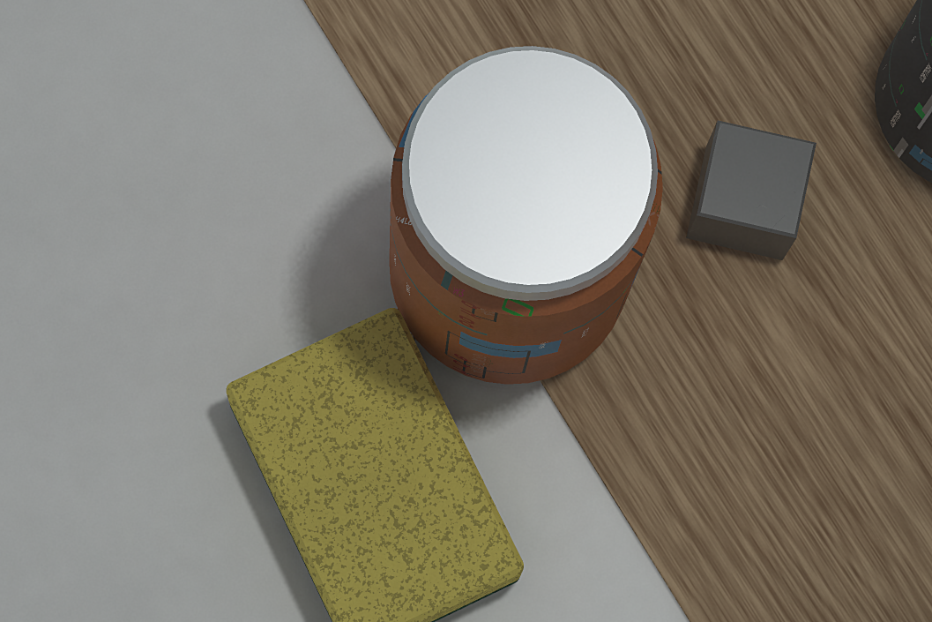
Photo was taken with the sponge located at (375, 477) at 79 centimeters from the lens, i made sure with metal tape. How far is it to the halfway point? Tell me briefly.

That would be 39.5 centimeters.

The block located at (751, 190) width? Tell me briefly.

3.1 centimeters

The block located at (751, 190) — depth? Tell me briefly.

Depth: 80.1 centimeters.

